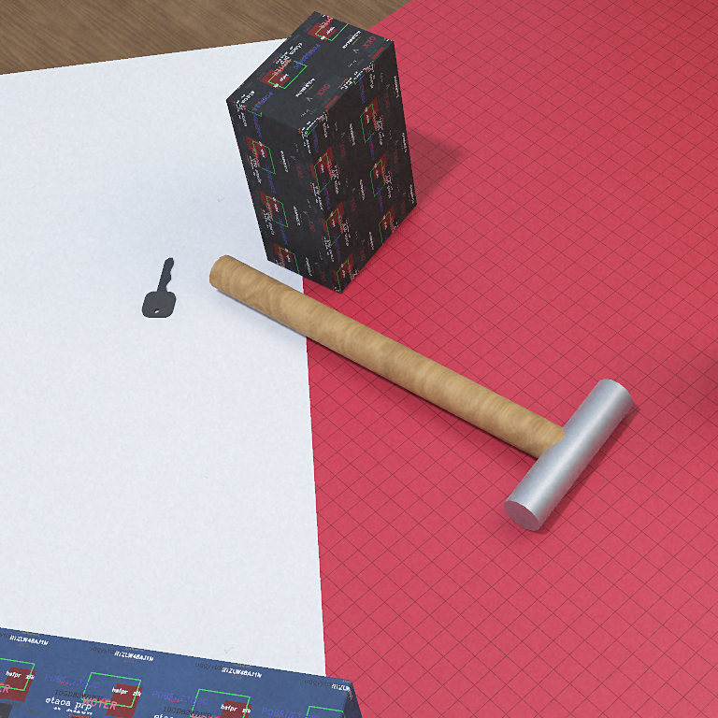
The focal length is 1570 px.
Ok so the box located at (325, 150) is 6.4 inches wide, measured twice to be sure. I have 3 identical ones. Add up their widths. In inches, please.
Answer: 19.2
